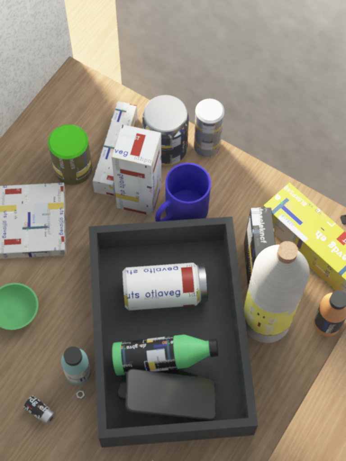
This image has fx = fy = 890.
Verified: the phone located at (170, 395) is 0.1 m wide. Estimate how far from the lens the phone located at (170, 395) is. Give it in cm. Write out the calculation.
True span = 10.0 cm, as given
Edges: (168, 416), (173, 374)
Apparent span = √((173 - 168)² + (416 - 374)²) = 42 px
Distance from the camera = focal length · true span / apparent span = 890 · 10.0 / 42 = 211.9 cm
